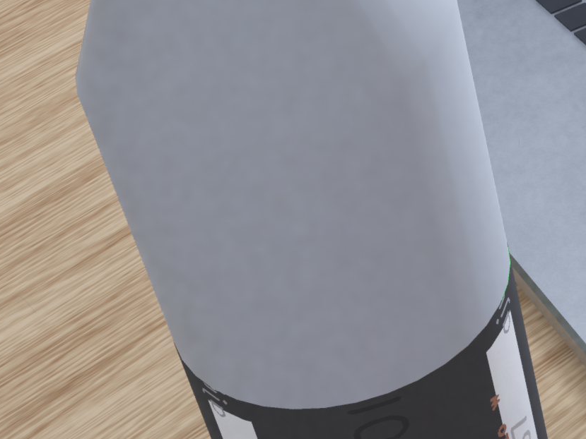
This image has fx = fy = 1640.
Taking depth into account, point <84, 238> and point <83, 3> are 21.3 cm apart.
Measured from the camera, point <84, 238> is 72.5 cm away.
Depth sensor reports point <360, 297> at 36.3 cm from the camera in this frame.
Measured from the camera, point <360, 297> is 36.3 cm away.
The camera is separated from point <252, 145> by 33.6 cm.
